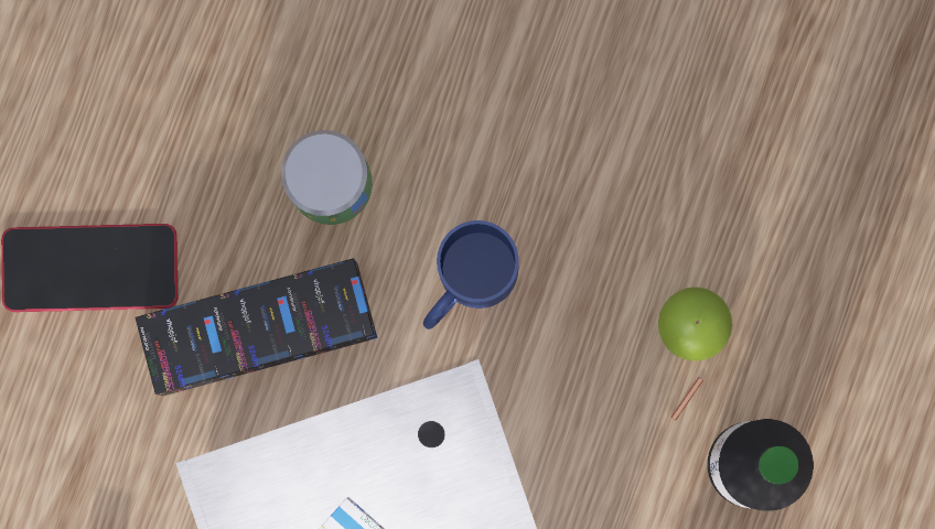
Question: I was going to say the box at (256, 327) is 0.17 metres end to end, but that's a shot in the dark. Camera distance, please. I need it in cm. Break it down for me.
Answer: Actual span ≈ 19.8 cm
Edge pixels: (146, 357), (366, 297)
Span in pixels = sqrt((366 - 146)^2 + (357 - 297)^2) = 228 px
Focal length ≈ 3120 px
Distance from the camera = focal length * actual span / span in pixels = 3120 * 19.8 / 228 = 270.9 cm
